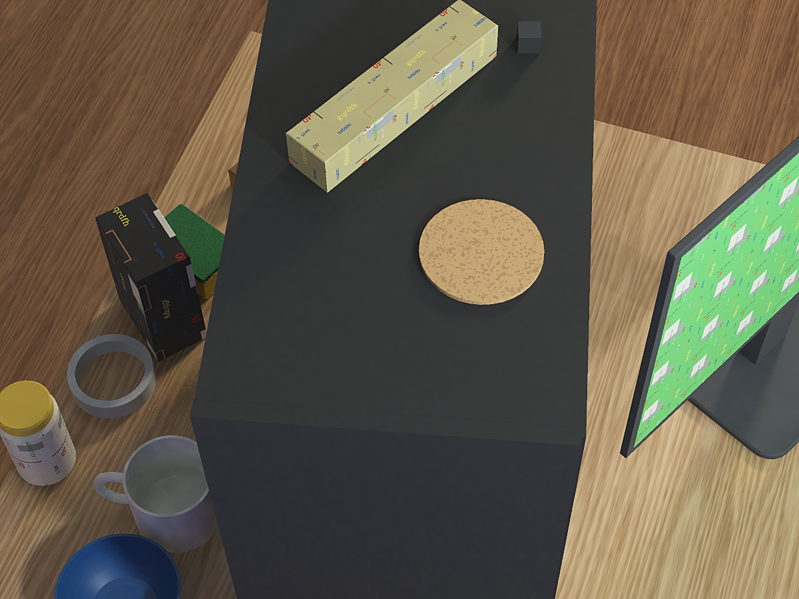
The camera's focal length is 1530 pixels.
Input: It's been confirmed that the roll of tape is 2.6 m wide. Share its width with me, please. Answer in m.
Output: That 2.6 m doesn't fit this picture. I'd estimate 0.09 m.
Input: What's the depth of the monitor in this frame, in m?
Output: 1.39 m.
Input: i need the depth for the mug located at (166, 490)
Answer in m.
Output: 1.6 m.
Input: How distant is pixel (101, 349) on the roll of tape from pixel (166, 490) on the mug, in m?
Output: 0.19 m.
